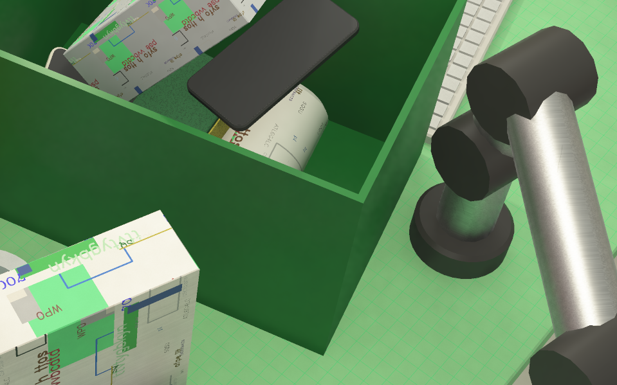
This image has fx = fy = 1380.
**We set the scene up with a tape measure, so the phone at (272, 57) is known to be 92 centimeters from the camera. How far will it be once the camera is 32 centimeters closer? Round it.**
It works out to 60 centimeters.

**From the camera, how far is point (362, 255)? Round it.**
93 centimeters from the camera.

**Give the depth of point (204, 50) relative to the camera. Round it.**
It's 84 centimeters away.

